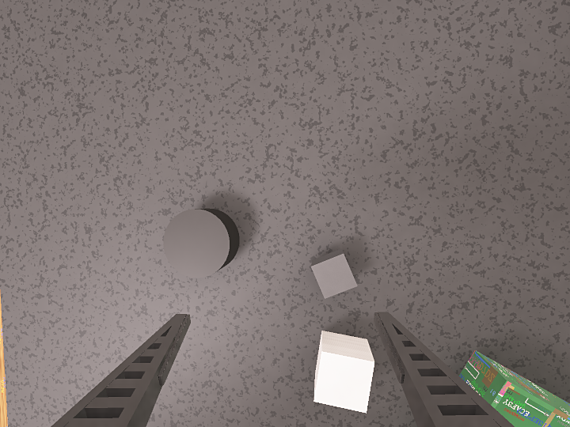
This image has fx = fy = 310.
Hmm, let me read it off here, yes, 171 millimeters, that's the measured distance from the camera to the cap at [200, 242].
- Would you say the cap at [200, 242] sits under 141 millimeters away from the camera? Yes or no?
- no
